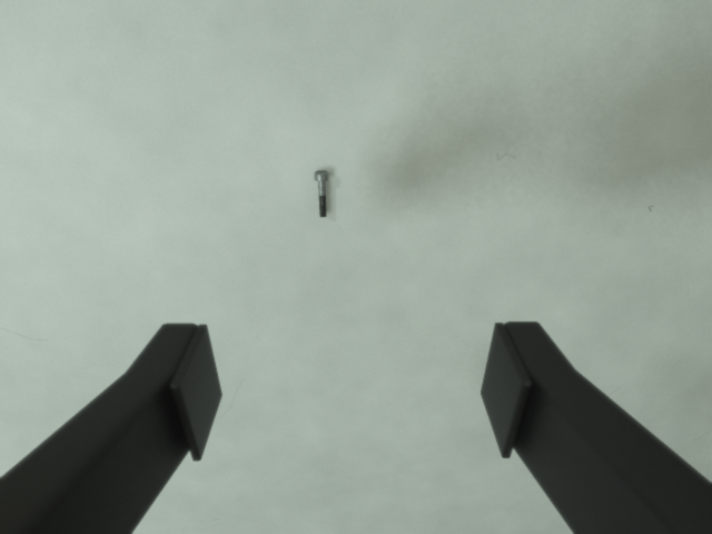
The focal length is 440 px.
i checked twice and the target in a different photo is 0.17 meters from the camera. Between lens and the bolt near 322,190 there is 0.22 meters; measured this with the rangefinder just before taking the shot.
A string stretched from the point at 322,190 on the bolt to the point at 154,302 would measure 0.12 meters.
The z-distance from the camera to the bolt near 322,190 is 0.22 meters.
